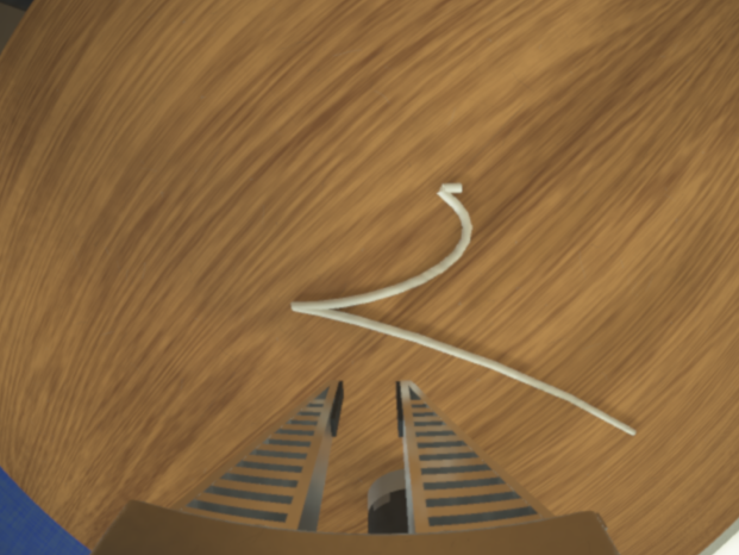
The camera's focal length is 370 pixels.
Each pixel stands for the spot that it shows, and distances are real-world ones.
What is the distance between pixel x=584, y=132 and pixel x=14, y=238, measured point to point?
About 308mm, straight-line.
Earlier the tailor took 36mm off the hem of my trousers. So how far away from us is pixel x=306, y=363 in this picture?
163mm, roughly.
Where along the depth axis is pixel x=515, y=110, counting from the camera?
I'd say 134mm.
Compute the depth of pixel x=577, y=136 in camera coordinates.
Close to 136mm.
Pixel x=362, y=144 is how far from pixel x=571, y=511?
About 268mm, straight-line.
